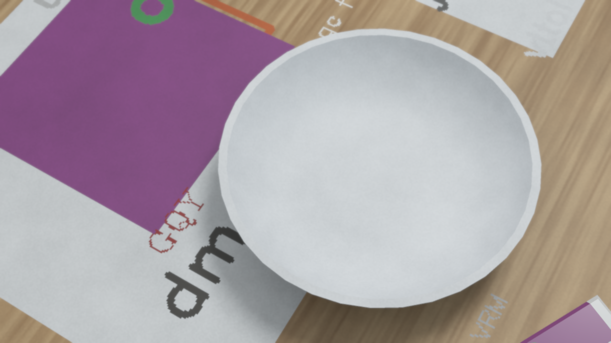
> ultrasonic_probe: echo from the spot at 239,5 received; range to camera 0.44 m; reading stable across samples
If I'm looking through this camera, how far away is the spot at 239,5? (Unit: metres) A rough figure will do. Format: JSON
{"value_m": 0.44}
